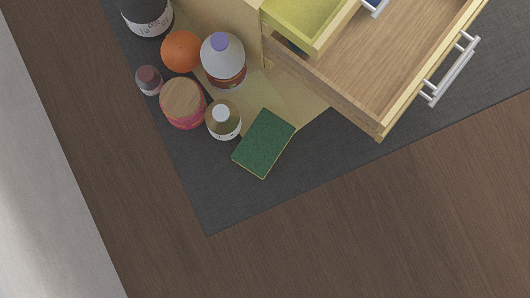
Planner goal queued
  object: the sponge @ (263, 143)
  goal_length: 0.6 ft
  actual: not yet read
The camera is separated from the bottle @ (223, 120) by 7.7 ft.
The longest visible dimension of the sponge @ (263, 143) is 0.4 ft.
